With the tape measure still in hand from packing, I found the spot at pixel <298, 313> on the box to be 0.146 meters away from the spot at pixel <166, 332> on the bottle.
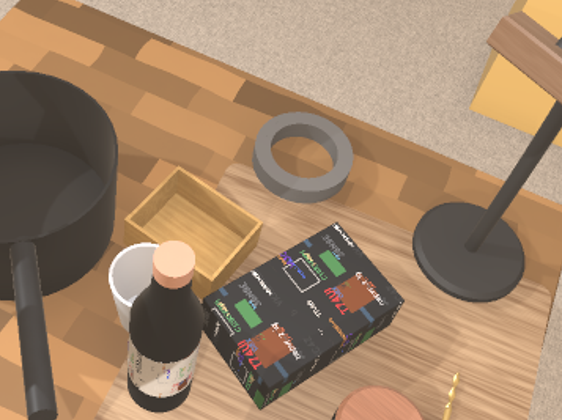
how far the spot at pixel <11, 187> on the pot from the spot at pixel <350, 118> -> approx. 0.332 meters
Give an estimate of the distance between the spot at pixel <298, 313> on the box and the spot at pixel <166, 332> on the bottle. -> 0.146 meters
